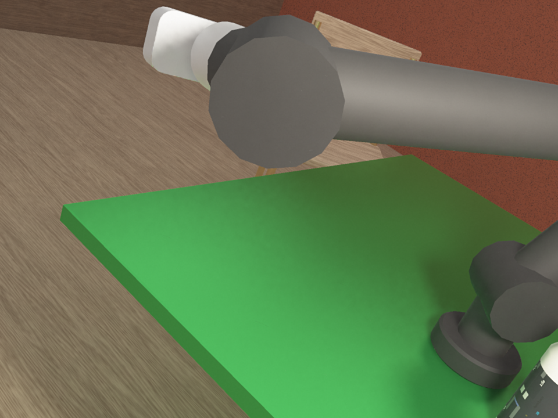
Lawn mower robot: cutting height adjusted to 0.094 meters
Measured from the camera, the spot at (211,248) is 0.832 meters away.
